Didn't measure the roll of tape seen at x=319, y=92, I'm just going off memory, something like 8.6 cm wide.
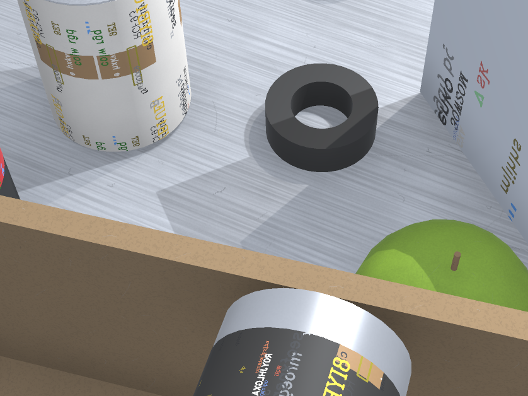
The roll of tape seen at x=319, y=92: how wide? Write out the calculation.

Distance from the camera ≈ 48.7 cm
Edge pixels: (265, 117), (377, 117)
Size in pixels = 377 - 265 = 112 px
Focal length ≈ 960 px
True size = distance from the camera * size in pixels / focal length = 48.7 * 112 / 960 = 5.7 cm
